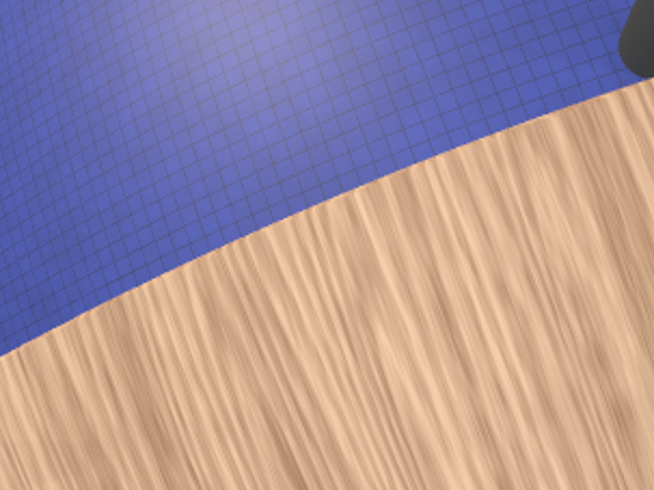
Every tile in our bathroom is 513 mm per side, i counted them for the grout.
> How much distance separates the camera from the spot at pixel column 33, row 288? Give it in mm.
It's roughly 1116 mm from the lens.
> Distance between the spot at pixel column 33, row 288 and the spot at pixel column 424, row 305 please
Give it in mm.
roughly 1020 mm
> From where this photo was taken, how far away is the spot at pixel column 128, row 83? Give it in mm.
It's 1068 mm away.
